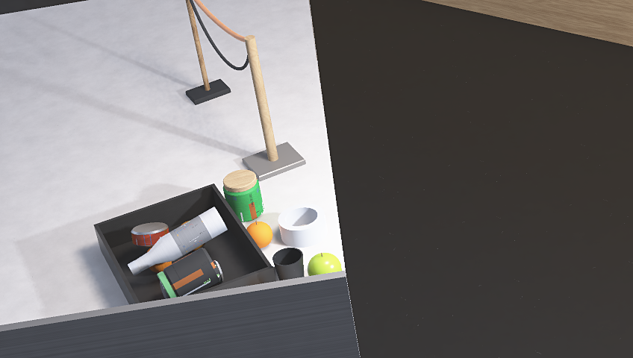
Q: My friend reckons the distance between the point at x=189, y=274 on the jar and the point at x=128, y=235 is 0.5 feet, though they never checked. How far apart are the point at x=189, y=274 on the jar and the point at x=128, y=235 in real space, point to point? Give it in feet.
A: Roughly 1.2 feet in a straight line.
